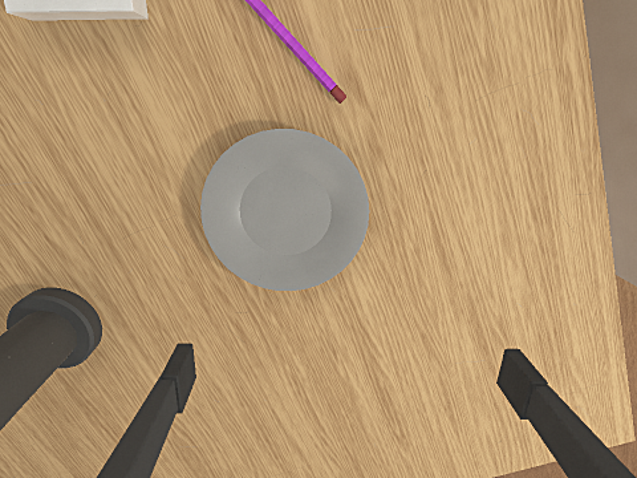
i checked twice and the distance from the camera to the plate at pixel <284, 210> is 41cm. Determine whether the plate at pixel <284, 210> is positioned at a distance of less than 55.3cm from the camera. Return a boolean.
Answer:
True
